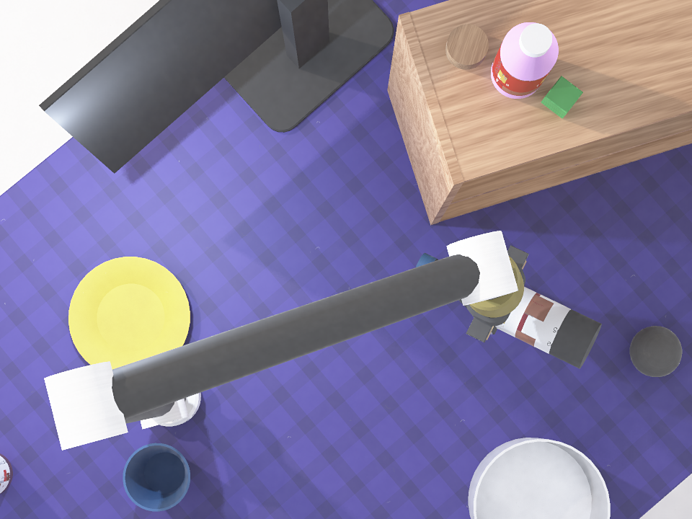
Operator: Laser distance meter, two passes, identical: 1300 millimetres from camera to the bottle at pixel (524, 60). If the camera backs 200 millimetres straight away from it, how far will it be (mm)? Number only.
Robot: 1500
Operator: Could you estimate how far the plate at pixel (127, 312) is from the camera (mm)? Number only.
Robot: 1770
